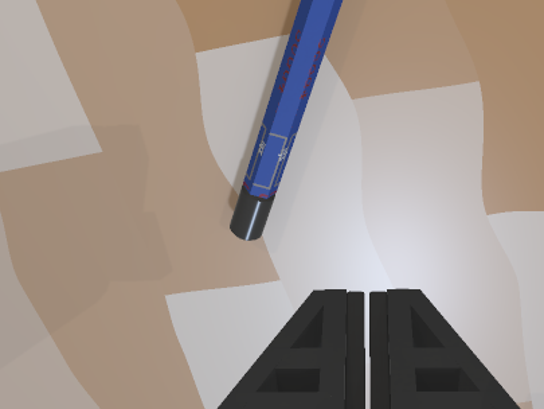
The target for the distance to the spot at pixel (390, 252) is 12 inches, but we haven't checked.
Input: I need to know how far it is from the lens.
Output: 8.8 inches
